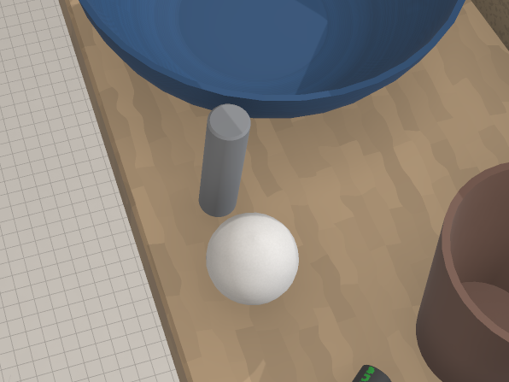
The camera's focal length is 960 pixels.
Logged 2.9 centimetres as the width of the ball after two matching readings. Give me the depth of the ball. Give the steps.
Actual size ≈ 2.9 cm (your figure)
Endpoints: (206, 258), (298, 258)
Apparent size = 298 - 206 = 92 px
Distance from the camera = focal length · actual size / apparent size = 960 · 2.9 / 92 = 30.3 cm
